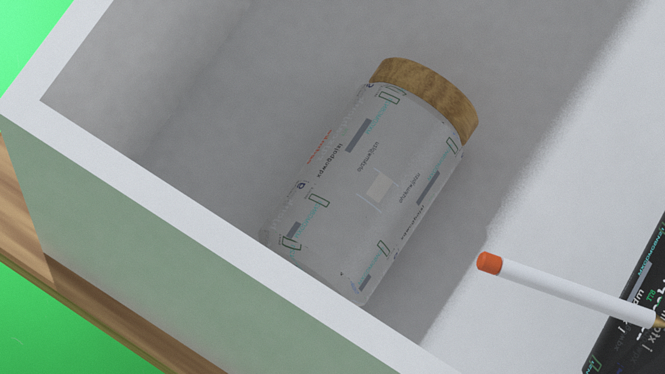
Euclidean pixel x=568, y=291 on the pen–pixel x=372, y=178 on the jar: 14.8 cm
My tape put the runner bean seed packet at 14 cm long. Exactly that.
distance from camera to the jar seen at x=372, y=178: 90.7 cm
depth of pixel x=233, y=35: 98.8 cm
